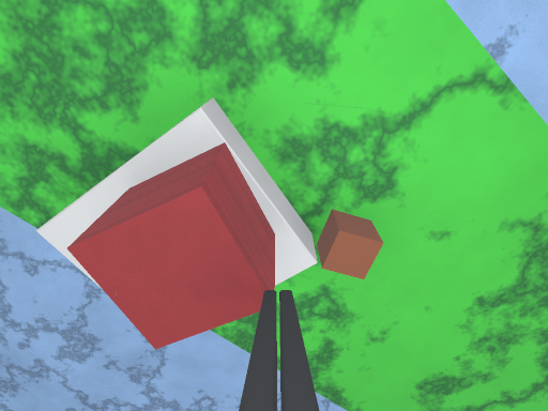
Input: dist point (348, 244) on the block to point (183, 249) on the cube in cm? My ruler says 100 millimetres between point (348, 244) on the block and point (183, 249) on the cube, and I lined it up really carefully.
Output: 10 cm
